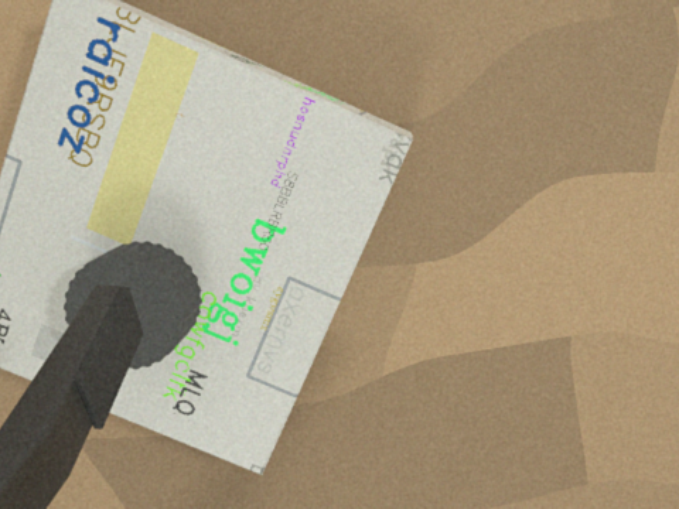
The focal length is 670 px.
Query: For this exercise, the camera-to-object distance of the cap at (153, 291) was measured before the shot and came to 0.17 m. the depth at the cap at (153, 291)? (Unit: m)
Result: 0.17
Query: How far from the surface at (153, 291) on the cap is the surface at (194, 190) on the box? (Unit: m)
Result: 0.029
